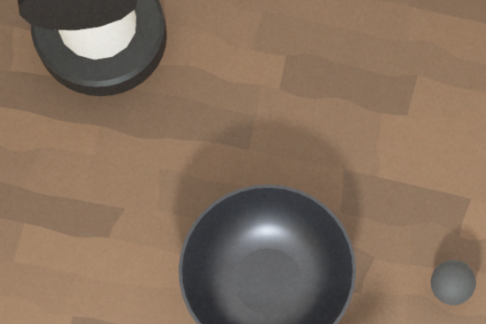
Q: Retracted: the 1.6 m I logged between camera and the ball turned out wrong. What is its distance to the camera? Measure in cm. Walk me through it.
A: Physical size ≈ 4.1 cm
Opposite edges: (431, 282), (475, 282)
Apparent size = 475 − 431 = 44 px
Focal length ≈ 1220 px
Depth = focal length × physical size / apparent size = 1220 × 4.1 / 44 = 113.7 cm
